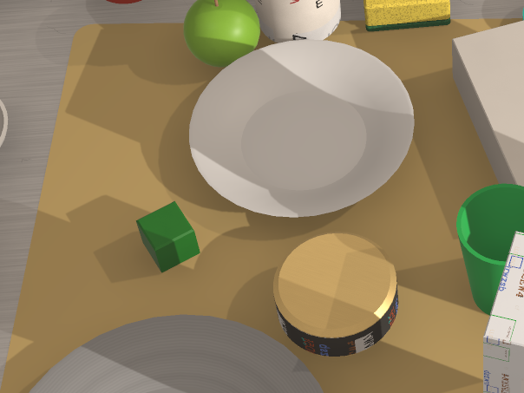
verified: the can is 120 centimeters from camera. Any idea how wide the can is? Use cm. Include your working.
Depth ≈ 120.0 cm (from the question)
Edge pixels: (275, 300), (396, 288)
Size in the image = sqrt((396 - 275)^2 + (300 - 288)^2) = 122 px
Focal length ≈ 1500 px
Physical size = depth * size in the image / focal length = 120.0 * 122 / 1500 = 9.8 cm
